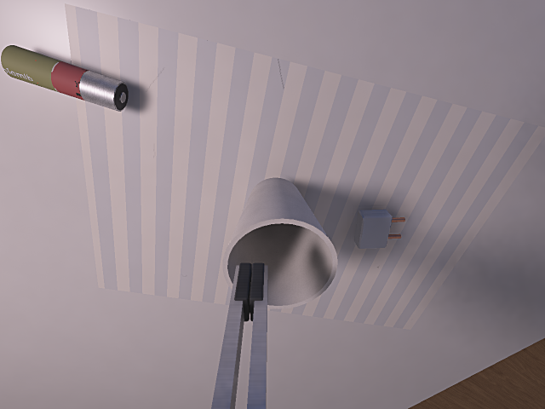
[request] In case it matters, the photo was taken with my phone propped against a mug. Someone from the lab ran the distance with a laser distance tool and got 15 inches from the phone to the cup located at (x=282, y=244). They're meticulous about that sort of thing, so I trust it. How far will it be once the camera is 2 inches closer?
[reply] 13 inches
